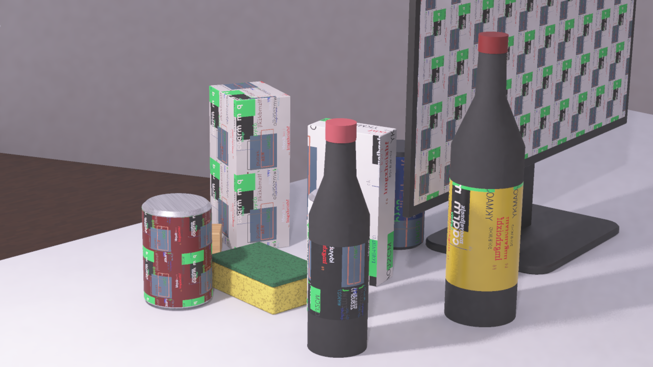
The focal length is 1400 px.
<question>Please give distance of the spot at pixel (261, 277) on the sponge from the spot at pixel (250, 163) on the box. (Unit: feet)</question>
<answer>0.6 ft.</answer>
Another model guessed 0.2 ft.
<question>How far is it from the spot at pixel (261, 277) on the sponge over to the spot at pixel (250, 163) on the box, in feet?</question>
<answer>0.6 ft.</answer>
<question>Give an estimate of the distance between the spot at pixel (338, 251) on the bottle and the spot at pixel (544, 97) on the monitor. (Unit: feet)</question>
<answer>1.5 ft.</answer>
